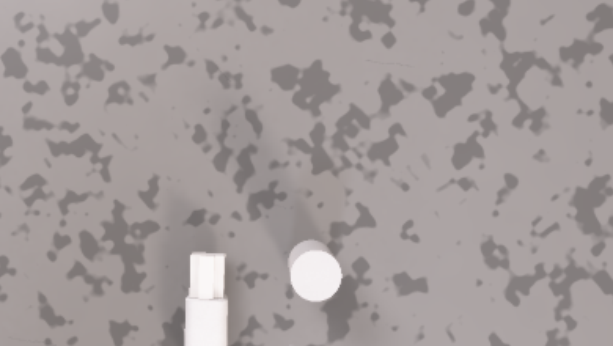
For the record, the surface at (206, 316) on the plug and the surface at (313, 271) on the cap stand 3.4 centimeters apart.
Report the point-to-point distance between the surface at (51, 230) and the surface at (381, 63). Approx. 10.3 centimeters.
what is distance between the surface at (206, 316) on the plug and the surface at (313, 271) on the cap 3.4 centimeters.
